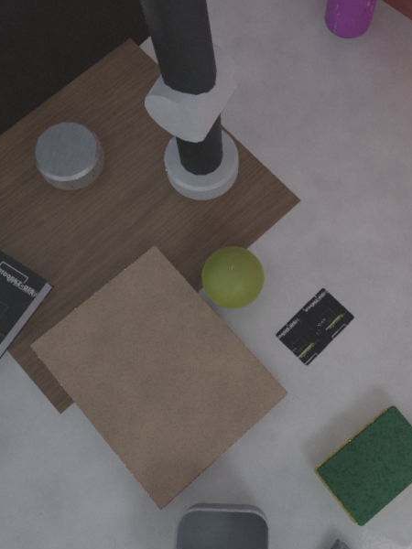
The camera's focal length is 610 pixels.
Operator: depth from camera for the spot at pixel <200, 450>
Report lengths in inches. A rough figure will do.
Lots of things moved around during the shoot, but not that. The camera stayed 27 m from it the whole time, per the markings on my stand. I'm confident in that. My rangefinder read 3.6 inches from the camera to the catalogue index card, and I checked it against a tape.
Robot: 27 m can't be right. It looks like about 27 inches.
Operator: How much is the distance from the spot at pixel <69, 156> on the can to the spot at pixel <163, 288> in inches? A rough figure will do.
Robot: It's about 8 inches.
